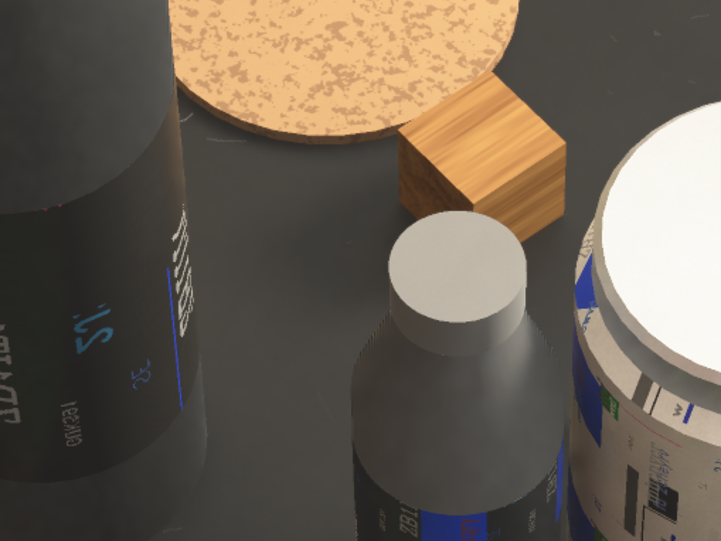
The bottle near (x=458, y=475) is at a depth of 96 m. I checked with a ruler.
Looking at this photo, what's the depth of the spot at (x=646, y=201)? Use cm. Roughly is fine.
96 cm
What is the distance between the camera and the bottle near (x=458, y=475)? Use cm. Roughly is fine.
Roughly 96 cm. The 96 m figure must have the wrong number or unit.
